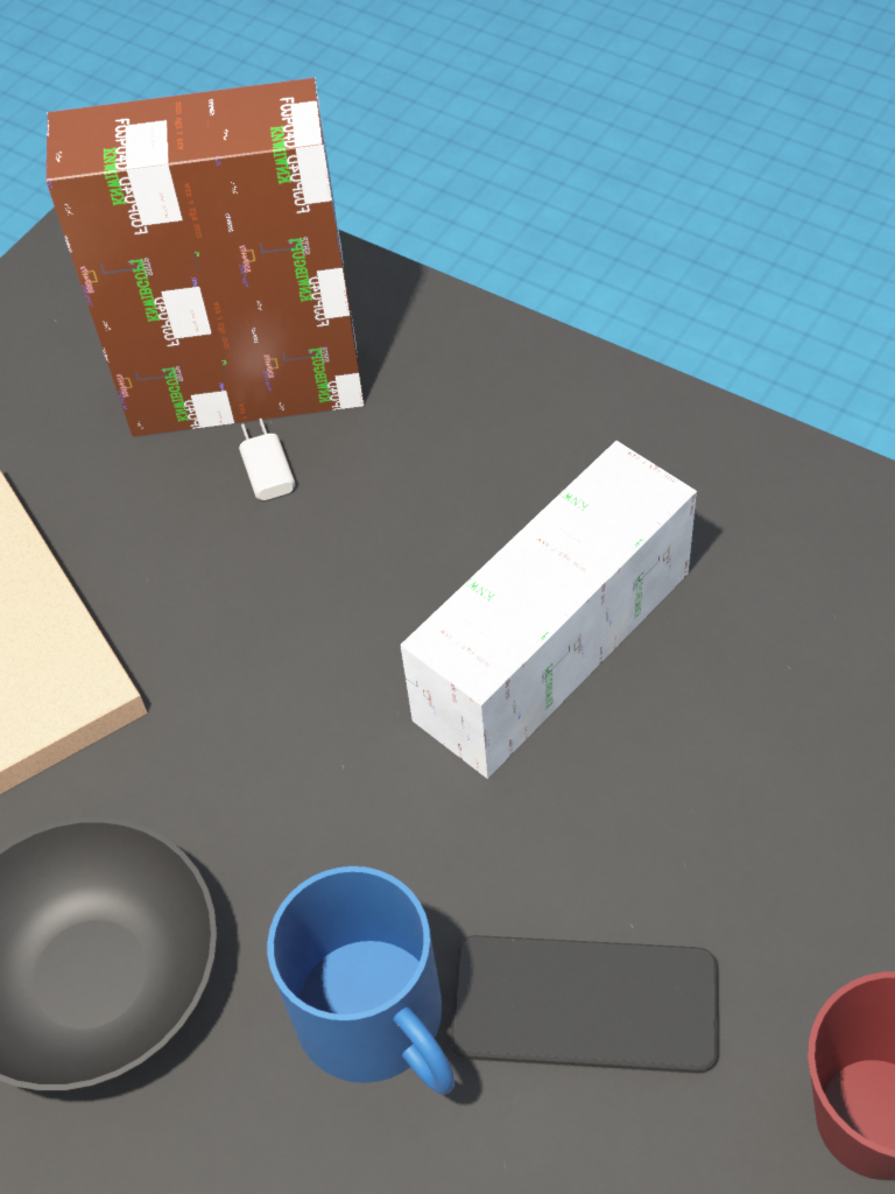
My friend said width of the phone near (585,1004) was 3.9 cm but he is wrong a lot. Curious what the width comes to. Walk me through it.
Depth ≈ 89.2 cm
Opposite edges: (582, 1065), (589, 941)
Apparent size = √((589 - 582)² + (1065 - 941)²) = 124 px
Focal length ≈ 1660 px
Actual size = depth · apparent size / focal length = 89.2 · 124 / 1660 = 6.7 cm
